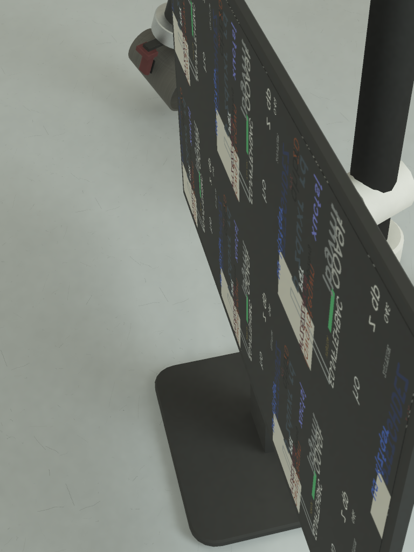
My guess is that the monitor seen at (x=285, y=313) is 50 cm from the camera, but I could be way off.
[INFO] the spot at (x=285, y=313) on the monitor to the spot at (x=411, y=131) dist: 74 cm
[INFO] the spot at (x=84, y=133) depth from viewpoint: 129 cm
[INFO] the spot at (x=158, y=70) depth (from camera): 123 cm
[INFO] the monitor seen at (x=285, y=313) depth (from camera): 61 cm
